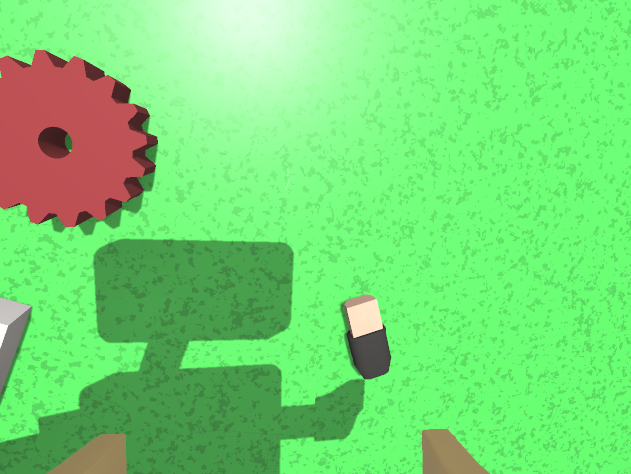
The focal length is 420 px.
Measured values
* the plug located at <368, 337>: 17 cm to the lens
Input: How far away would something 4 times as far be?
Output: 68 cm.
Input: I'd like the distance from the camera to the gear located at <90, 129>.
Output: 12.4 cm.
